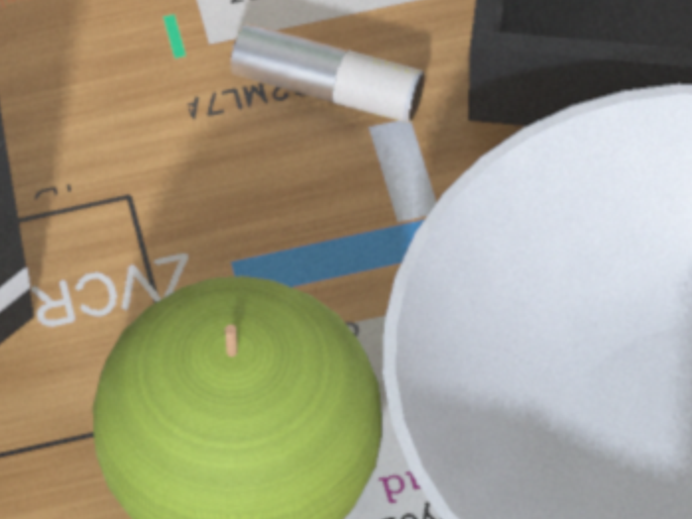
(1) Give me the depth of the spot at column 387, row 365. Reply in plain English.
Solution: The spot at column 387, row 365 sits 91 centimetres from the camera.
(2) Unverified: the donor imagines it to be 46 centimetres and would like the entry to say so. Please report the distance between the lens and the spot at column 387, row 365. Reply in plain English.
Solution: The camera sees the spot at column 387, row 365 at a depth of 91 centimetres.
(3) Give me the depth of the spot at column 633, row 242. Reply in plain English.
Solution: The depth of the spot at column 633, row 242 is 96.5 centimetres.
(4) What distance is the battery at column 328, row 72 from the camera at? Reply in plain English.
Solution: The battery at column 328, row 72 is at a depth of 99.6 centimetres.
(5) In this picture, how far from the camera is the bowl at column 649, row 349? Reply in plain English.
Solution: The camera sees the bowl at column 649, row 349 at a depth of 96 centimetres.
